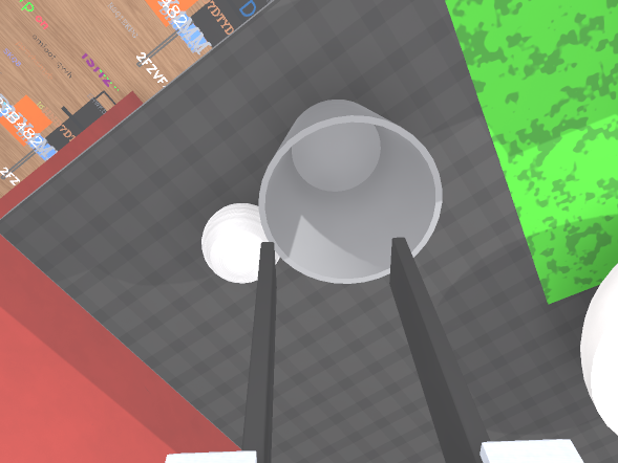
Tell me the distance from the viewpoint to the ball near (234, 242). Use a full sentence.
Relative to the camera, the ball near (234, 242) sits at a depth of 30.4 centimeters.
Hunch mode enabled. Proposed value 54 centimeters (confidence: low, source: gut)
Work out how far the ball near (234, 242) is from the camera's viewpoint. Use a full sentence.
The camera is separated from the ball near (234, 242) by 30.4 centimeters.
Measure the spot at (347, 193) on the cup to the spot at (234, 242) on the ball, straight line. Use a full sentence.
A straight line from the spot at (347, 193) on the cup to the spot at (234, 242) on the ball would be 8 centimeters long.
